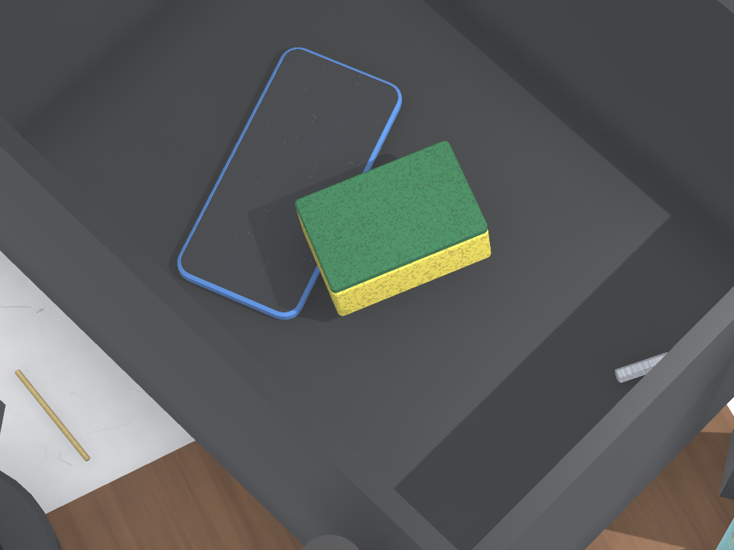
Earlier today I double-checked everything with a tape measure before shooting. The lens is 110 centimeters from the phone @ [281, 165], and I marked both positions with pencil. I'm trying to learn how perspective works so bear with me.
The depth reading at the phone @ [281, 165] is 110 centimeters.
